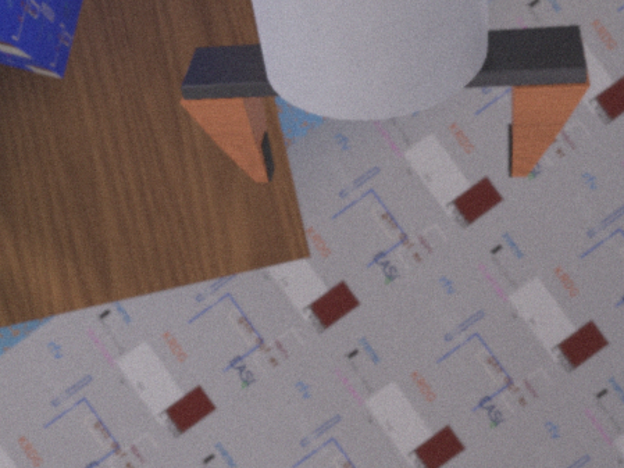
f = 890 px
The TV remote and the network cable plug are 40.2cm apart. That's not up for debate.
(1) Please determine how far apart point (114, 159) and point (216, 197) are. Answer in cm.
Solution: around 6.7cm
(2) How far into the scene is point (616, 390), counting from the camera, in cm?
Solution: around 149.9cm
